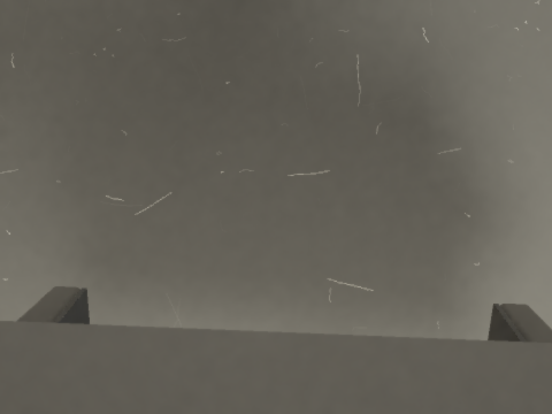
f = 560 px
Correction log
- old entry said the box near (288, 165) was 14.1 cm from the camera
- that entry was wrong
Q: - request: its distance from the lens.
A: 16.4 cm
